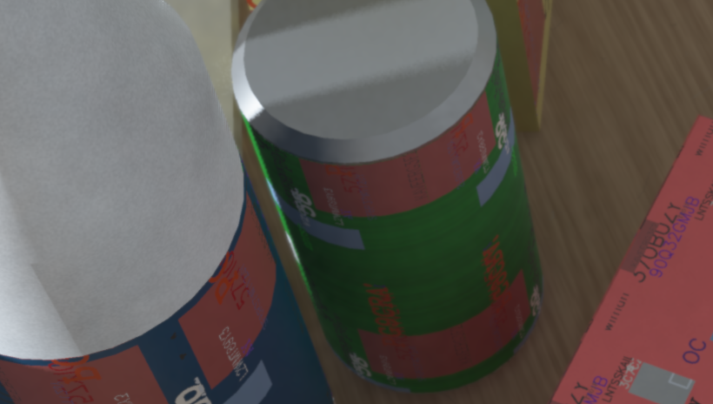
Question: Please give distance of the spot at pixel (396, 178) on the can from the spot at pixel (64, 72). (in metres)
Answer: 0.12 metres.

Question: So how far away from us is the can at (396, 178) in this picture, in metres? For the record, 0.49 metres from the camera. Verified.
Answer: 0.49 metres.

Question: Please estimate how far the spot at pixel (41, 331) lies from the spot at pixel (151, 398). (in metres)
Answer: 0.04 metres.

